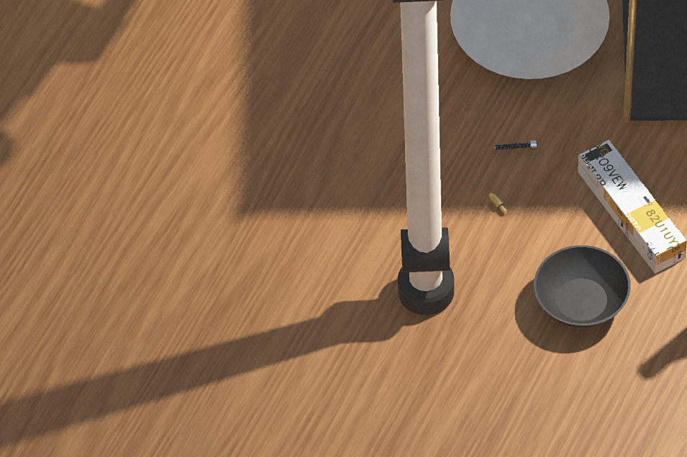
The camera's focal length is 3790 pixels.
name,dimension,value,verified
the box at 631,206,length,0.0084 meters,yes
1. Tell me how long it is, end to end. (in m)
That 0.0084 meters doesn't fit this picture. I'd estimate 0.19 meters.
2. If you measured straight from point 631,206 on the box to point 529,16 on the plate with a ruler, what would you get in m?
0.35 meters
